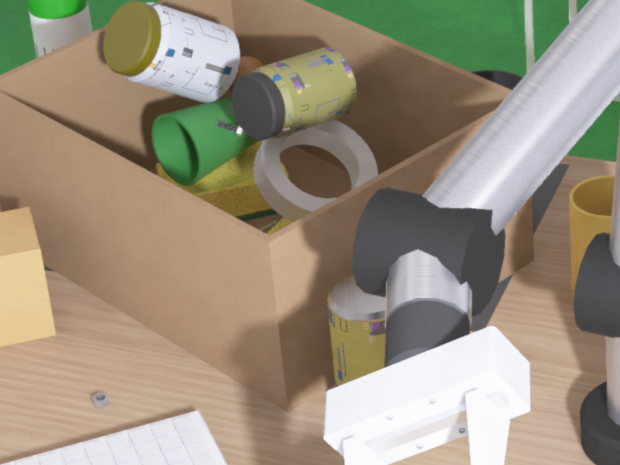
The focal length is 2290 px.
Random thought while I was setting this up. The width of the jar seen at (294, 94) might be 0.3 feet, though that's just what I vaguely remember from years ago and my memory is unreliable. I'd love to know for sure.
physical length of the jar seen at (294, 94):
0.4 feet
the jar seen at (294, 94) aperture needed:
0.2 feet
